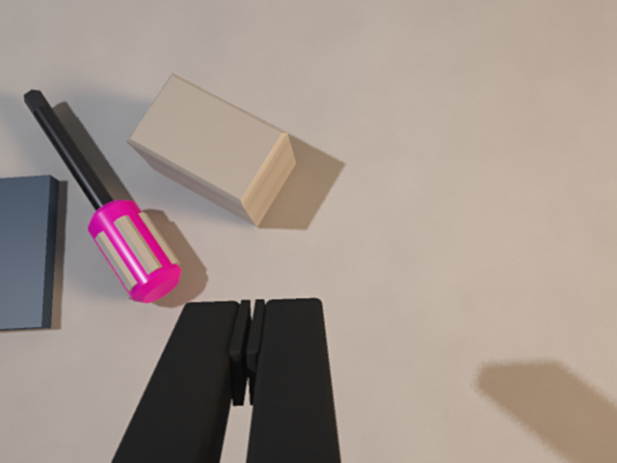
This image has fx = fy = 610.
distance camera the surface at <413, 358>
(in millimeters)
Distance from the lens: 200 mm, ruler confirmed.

200

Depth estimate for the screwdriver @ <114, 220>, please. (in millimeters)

199

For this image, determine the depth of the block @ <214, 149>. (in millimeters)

190

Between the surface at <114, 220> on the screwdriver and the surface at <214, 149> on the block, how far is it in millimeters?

42

